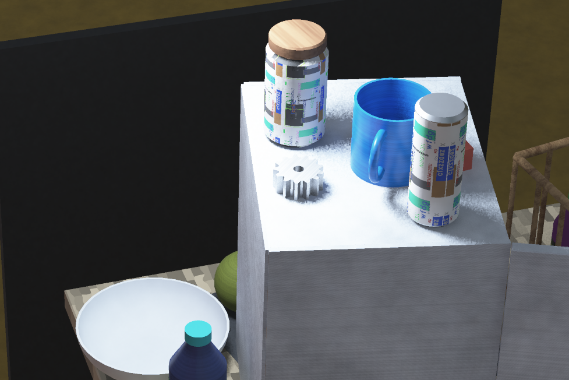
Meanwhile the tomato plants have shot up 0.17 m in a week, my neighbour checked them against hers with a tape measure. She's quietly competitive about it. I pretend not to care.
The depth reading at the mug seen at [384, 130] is 2.15 m.
